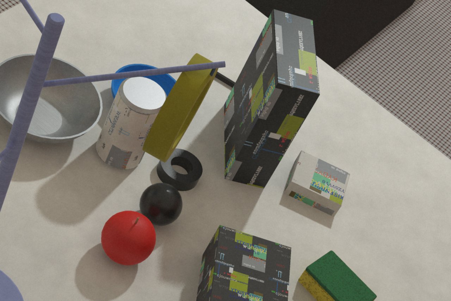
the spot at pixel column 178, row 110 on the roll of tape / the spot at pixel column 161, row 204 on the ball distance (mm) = 428
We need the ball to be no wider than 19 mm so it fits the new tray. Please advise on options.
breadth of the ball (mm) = 55
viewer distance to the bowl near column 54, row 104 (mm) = 1528
